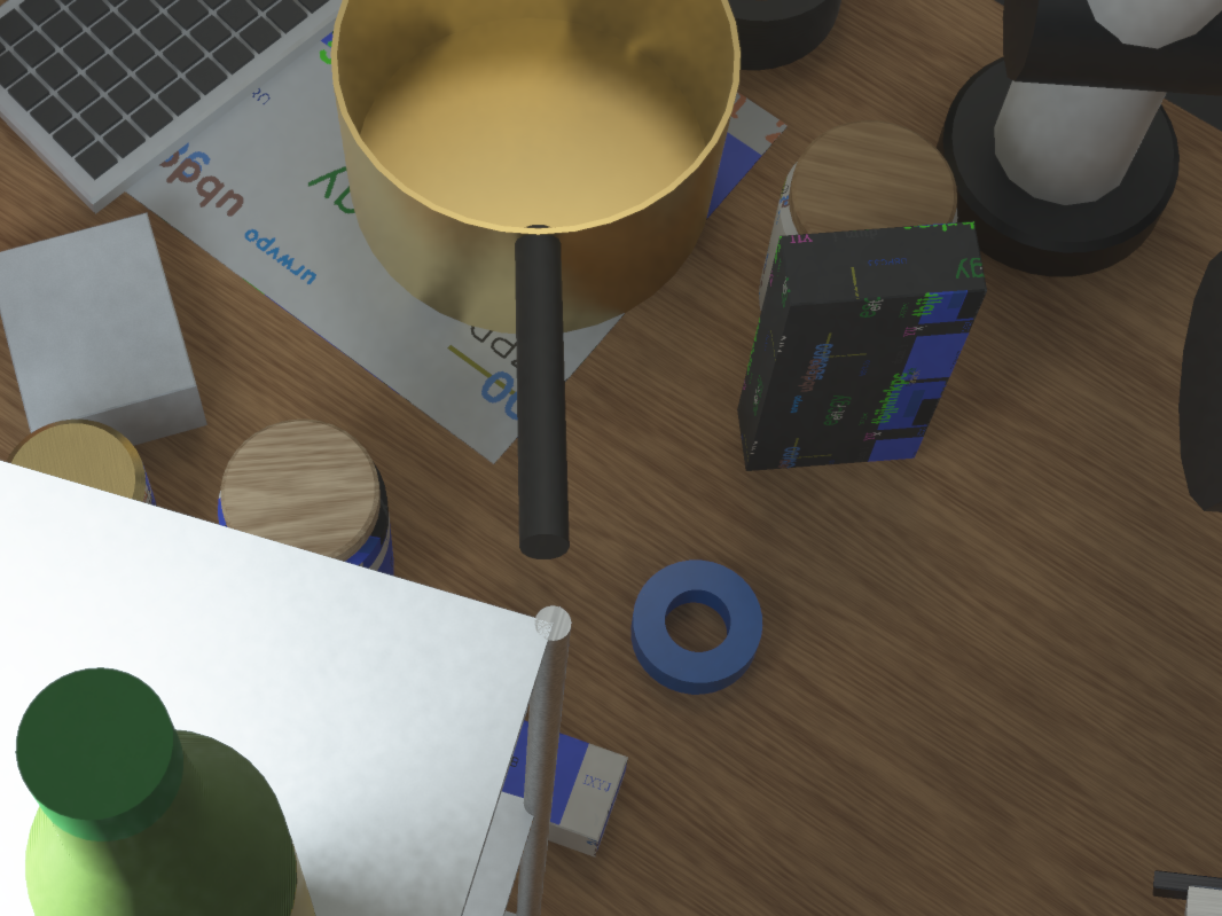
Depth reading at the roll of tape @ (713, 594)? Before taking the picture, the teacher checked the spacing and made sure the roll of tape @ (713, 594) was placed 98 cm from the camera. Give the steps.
Distance from the camera = 98.0 cm (your figure)
So the depth is 98.0 cm.
